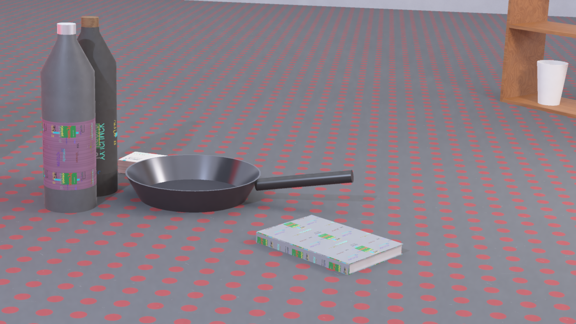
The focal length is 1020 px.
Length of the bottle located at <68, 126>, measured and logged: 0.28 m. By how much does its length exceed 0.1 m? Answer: 0.18 m
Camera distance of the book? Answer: 1.38 m
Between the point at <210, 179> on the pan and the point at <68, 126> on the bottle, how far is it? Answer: 0.3 m
